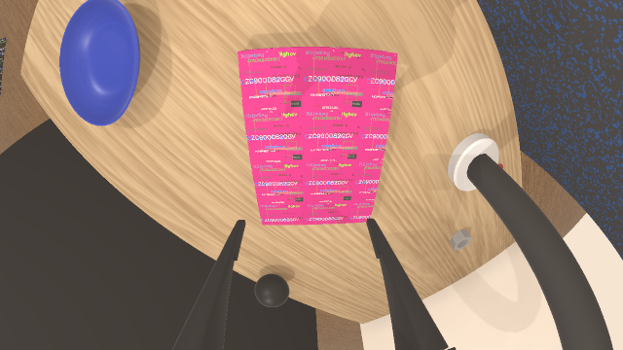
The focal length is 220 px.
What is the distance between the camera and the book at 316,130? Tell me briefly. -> Measured from the camera, the book at 316,130 is 215 mm away.
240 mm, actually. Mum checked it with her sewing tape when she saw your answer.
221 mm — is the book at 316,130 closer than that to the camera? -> no
